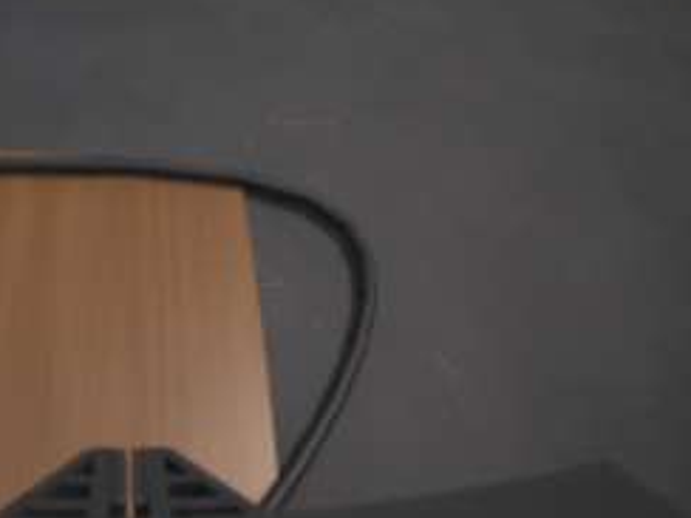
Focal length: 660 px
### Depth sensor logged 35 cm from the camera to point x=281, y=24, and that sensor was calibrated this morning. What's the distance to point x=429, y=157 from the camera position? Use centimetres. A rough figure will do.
Approx. 31 cm

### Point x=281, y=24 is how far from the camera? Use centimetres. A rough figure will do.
35 cm

